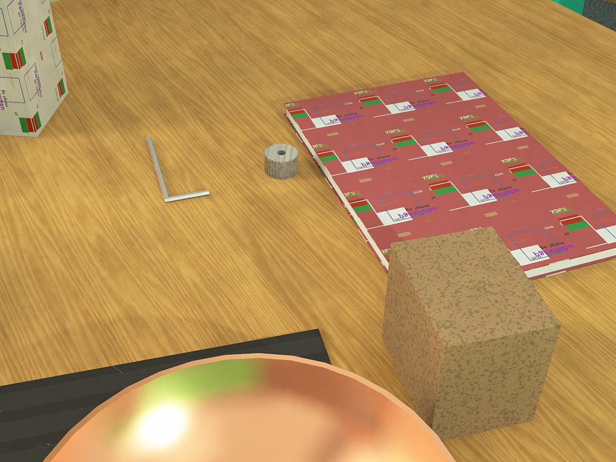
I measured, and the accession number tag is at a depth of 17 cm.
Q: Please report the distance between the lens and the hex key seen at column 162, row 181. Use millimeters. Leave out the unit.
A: 559
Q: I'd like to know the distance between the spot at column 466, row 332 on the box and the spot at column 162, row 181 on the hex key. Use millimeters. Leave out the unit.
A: 280
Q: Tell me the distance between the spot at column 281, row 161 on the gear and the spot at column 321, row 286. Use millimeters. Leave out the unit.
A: 117
